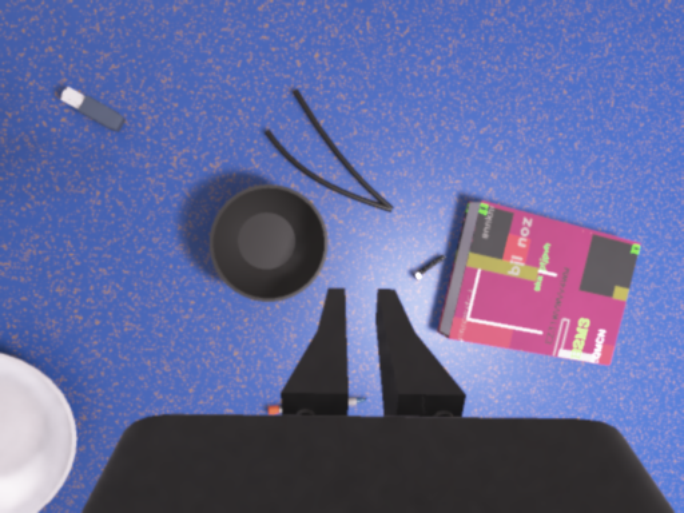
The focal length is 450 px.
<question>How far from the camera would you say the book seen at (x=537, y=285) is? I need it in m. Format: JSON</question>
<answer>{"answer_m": 0.471}</answer>
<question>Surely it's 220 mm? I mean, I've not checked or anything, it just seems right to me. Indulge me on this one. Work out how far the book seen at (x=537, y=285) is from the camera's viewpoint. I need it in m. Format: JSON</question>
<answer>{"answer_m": 0.471}</answer>
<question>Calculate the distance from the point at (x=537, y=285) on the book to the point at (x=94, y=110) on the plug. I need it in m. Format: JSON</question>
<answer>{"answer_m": 0.445}</answer>
